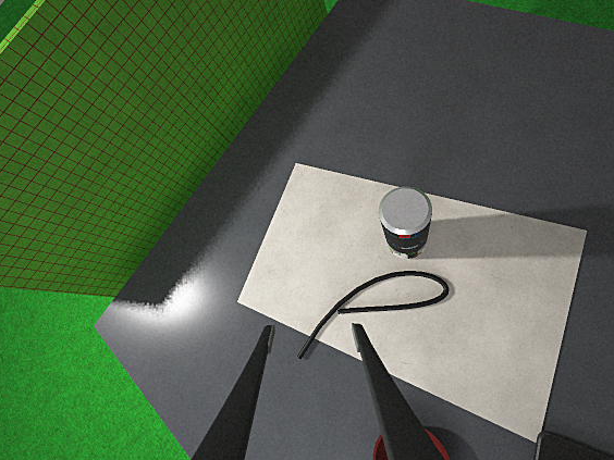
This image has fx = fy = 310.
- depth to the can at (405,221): 30.5 cm
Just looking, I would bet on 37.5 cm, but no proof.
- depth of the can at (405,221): 30.5 cm
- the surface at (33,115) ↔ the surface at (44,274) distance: 29.3 cm
